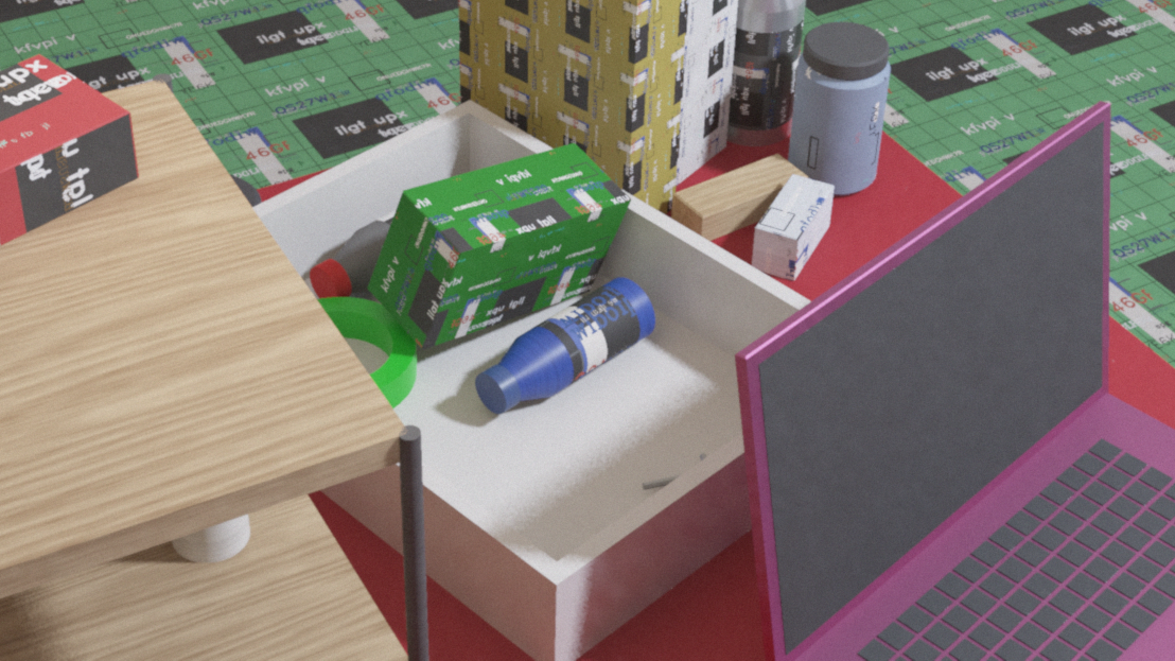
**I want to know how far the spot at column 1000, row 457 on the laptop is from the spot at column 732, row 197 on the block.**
about 0.33 m

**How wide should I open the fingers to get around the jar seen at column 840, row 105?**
about 0.07 m

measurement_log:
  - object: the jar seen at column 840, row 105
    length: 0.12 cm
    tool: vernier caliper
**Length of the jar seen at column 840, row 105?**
About 0.12 m, going by the photo. Is 0.12 cm a typo?

